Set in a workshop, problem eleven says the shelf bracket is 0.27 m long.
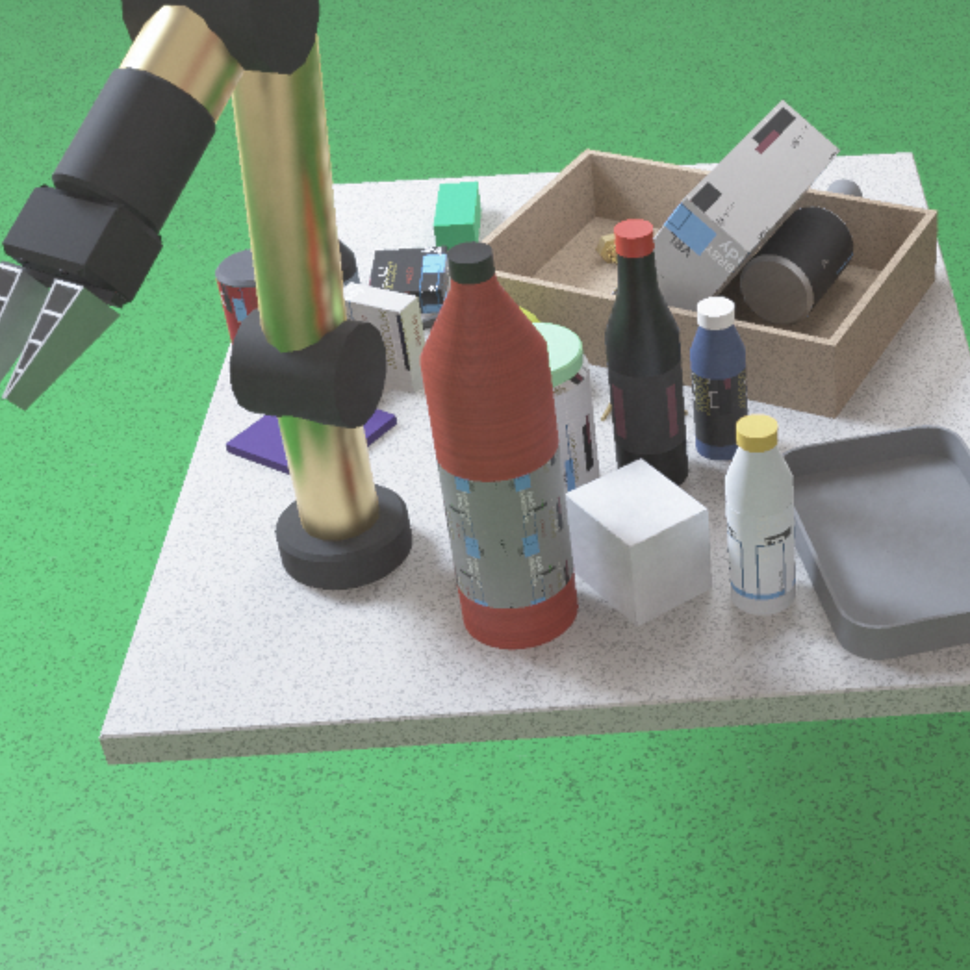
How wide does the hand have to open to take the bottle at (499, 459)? Around 0.08 m, I'd say.
